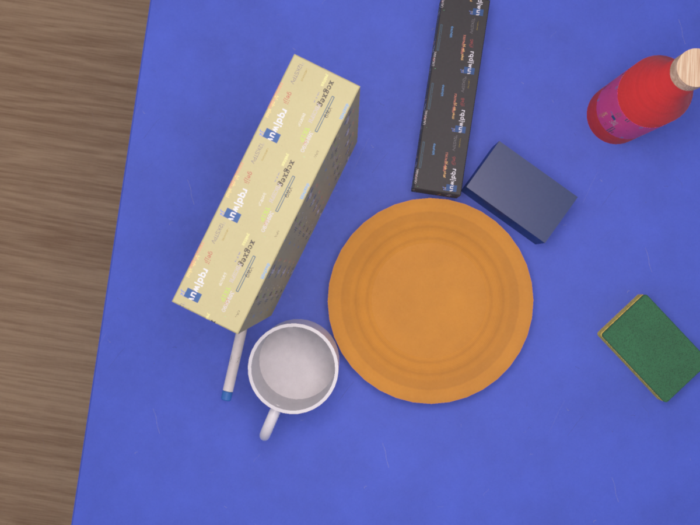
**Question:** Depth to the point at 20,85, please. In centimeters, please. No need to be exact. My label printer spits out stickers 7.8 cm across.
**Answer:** About 195 cm.

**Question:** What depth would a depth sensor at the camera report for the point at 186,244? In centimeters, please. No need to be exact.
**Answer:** About 100 cm.

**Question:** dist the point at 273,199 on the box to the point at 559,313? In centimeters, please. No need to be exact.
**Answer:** Around 41 cm.

